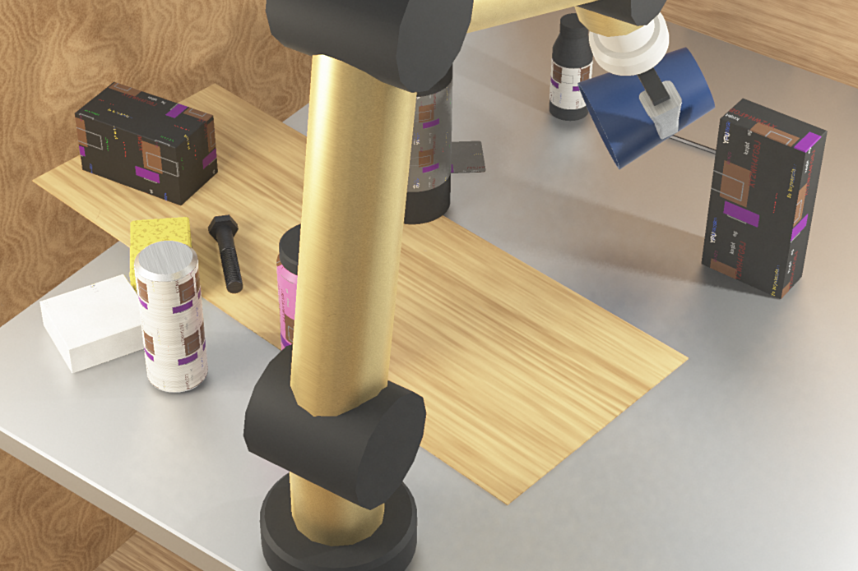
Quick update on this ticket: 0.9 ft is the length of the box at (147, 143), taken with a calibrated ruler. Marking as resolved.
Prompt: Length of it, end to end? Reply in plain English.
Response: 0.9 ft end to end.

